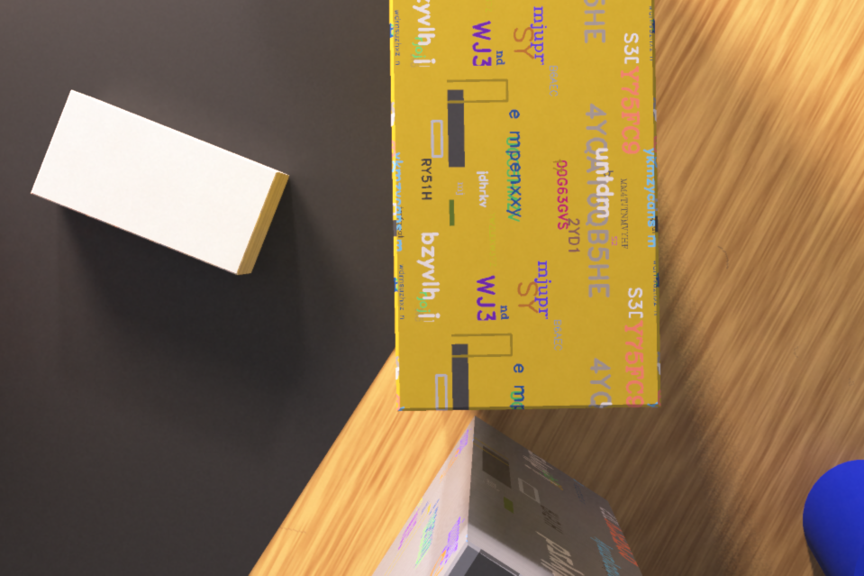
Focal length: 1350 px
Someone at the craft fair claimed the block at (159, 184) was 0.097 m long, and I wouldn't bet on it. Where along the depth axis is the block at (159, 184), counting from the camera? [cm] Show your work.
Physical size ≈ 8.4 cm
Opposite edges: (51, 141), (269, 227)
Size in the image = √((269 - 51)² + (227 - 141)²) = 234 px
Depth = focal length · physical size / size in the image = 1350 · 8.4 / 234 = 48.5 cm
